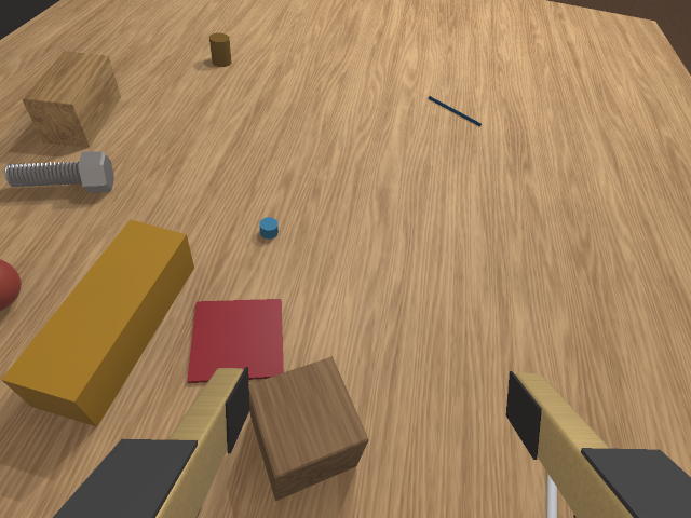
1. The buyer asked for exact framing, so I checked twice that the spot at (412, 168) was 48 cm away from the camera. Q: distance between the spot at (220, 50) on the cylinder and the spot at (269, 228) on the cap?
29.3 cm
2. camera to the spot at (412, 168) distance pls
48 cm
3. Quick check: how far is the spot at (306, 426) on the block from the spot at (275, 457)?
2.2 cm
